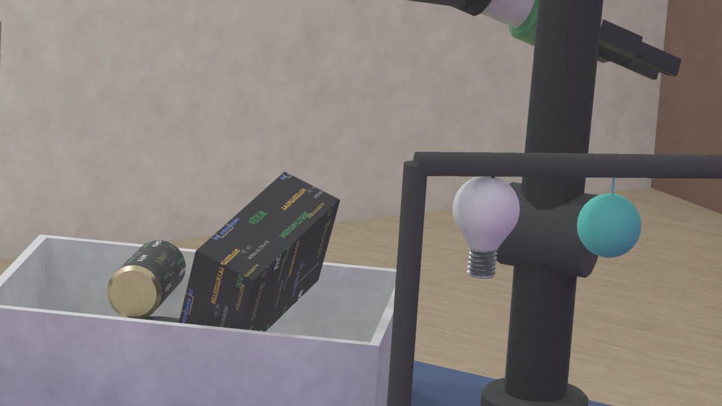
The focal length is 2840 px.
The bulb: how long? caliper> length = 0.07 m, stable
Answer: The true length of the bulb, not its pixel size, is 0.07 m.
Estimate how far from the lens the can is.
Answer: The can is at a depth of 2.06 m.
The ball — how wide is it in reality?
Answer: The true width of the ball is 0.04 m.
